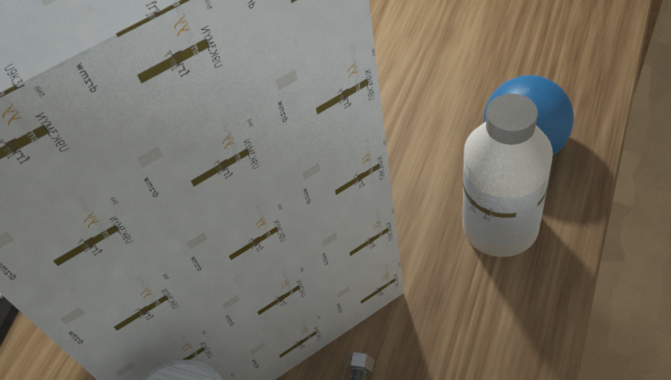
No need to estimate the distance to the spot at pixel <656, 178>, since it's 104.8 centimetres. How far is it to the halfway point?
52.4 centimetres.
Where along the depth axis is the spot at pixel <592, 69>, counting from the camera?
About 48.6 centimetres.
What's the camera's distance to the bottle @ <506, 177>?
About 35.4 centimetres.
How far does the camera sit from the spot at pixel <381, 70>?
About 51.2 centimetres.
